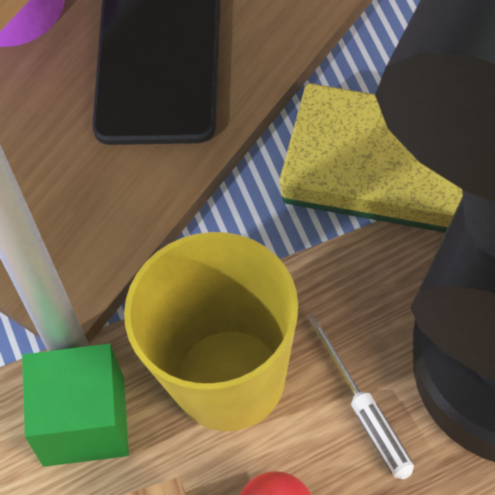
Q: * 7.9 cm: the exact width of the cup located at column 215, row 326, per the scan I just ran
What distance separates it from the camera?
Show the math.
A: True size: about 7.9 cm (from the question)
Opposite edges: (157, 380), (287, 270)
Size in the image = sqrt((287 - 157)^2 + (380 - 270)^2) = 170 px
Focal length: about 1590 px
Depth = focal length * true size / size in the image = 1590 * 7.9 / 170 = 73.9 cm
